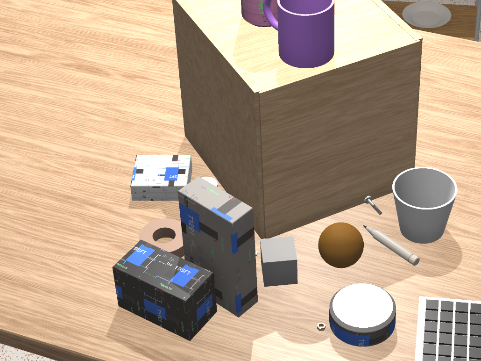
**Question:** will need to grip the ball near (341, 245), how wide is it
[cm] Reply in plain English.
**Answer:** Something like 6 centimetres.

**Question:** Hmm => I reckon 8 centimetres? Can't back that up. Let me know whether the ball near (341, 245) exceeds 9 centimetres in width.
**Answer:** Nope.

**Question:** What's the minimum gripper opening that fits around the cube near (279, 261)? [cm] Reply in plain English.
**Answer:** Something like 5 centimetres.

